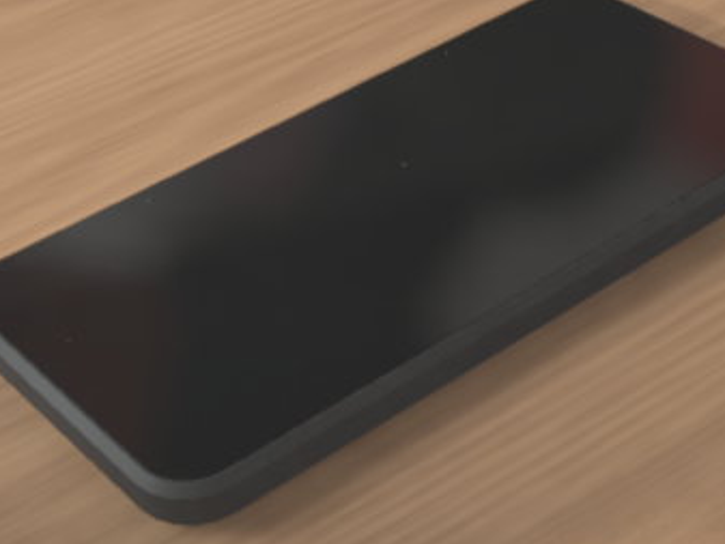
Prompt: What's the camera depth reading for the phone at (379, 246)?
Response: 281 millimeters

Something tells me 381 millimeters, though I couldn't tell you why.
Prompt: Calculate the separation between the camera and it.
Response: 281 millimeters

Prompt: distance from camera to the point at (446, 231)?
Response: 282 millimeters

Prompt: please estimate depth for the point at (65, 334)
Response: 269 millimeters

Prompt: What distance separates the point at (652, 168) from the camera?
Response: 292 millimeters

